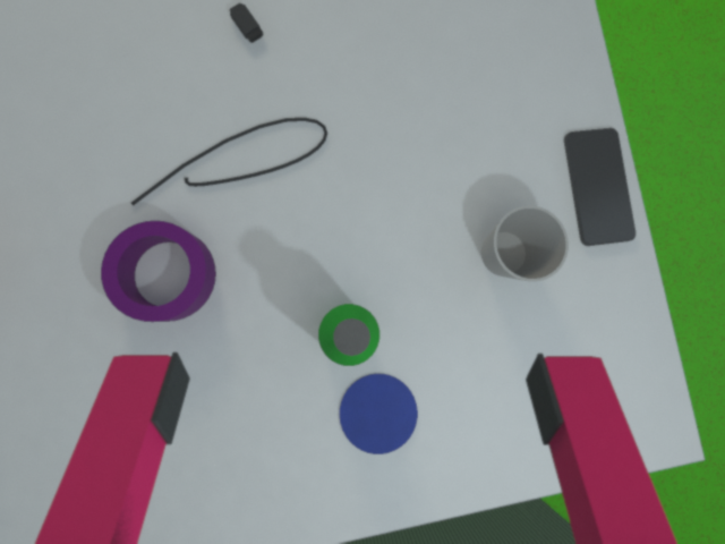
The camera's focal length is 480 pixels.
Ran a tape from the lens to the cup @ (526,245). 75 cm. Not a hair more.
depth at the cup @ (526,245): 75 cm.
